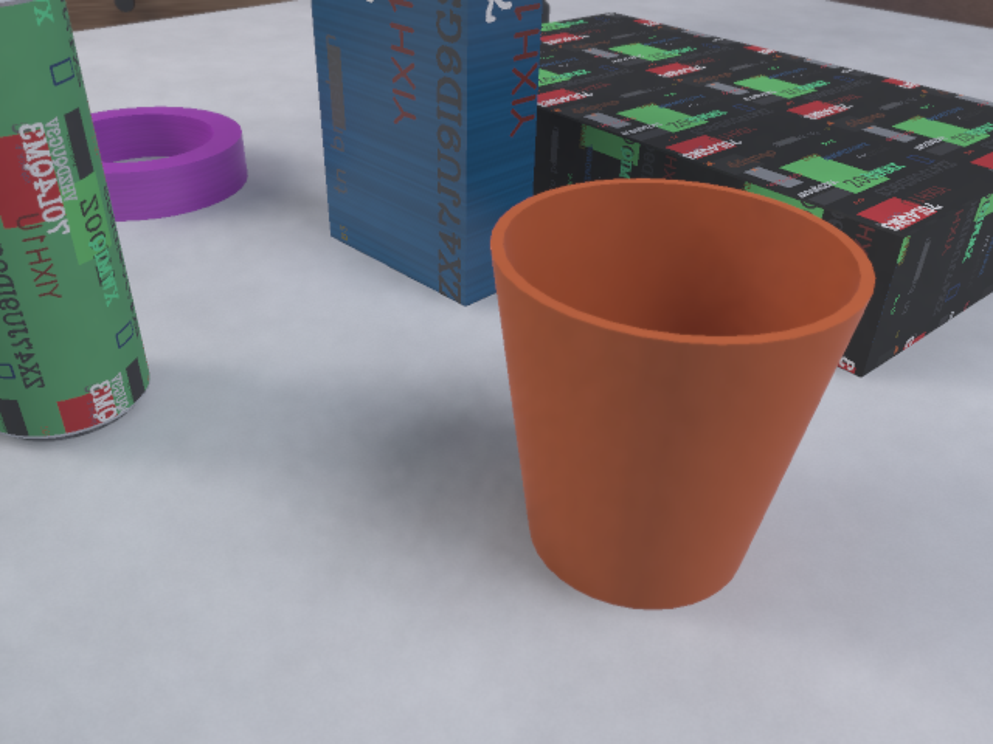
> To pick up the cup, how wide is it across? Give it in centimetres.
7.6 cm
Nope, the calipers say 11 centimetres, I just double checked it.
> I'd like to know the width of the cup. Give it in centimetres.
From what you told me, 11 cm.
